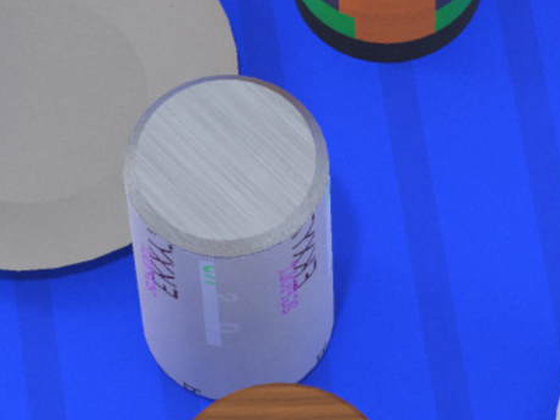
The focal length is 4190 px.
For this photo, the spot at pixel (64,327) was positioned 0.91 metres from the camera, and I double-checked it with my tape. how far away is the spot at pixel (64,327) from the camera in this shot 0.91 metres
